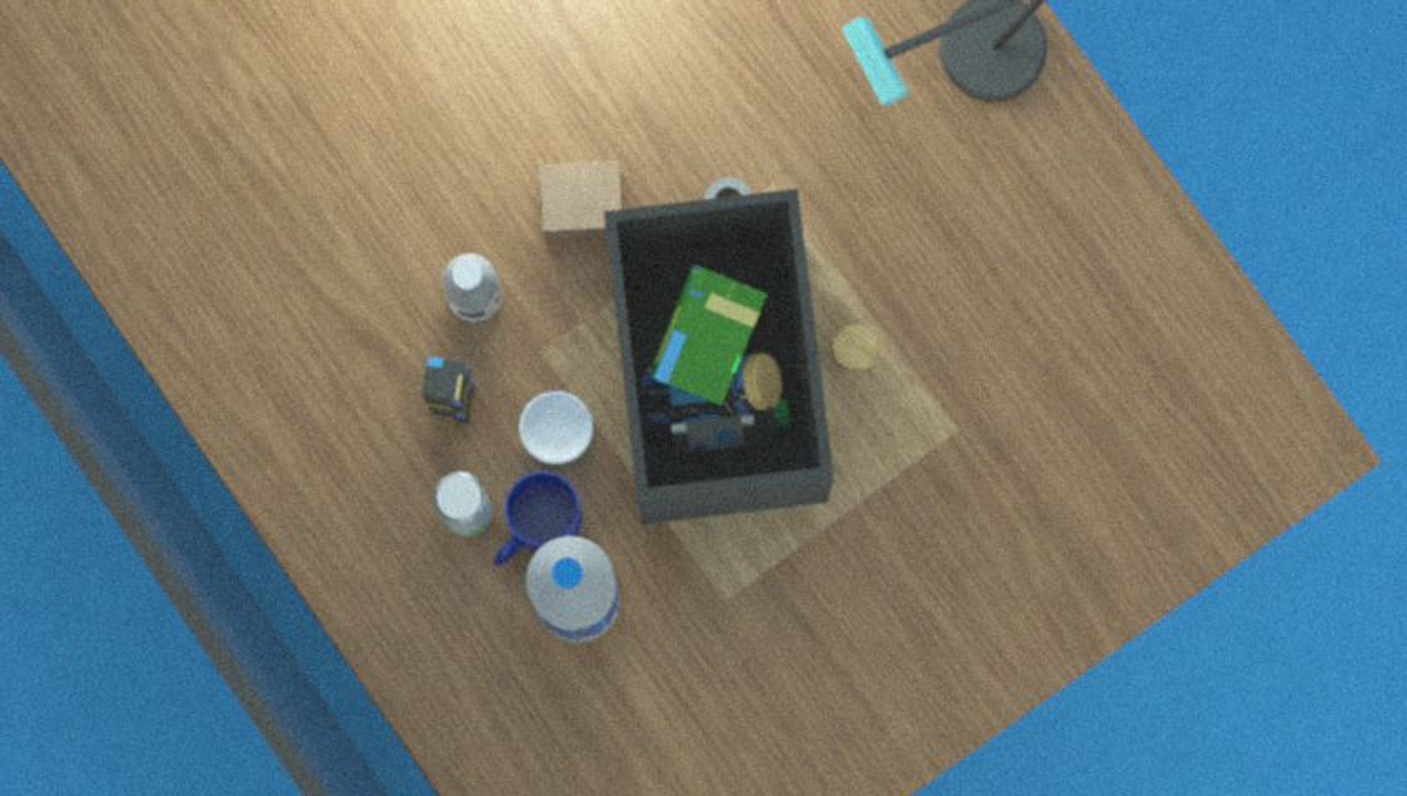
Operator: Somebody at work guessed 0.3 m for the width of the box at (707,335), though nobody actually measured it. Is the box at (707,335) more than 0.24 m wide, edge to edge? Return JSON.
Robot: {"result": false}
